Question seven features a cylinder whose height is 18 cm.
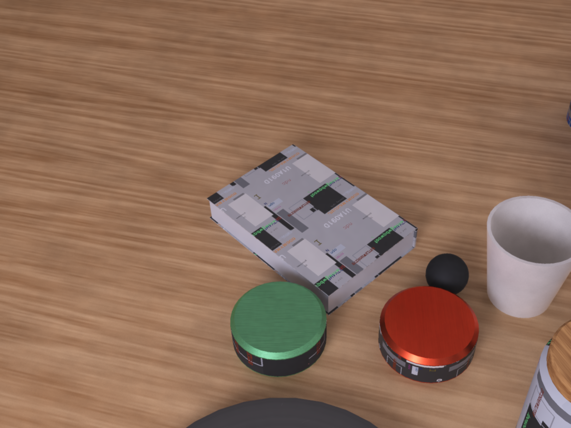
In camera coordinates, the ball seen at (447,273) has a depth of 69.6 cm.
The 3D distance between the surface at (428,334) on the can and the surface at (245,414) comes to 16.8 cm.
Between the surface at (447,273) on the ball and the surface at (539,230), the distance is 9.5 cm.
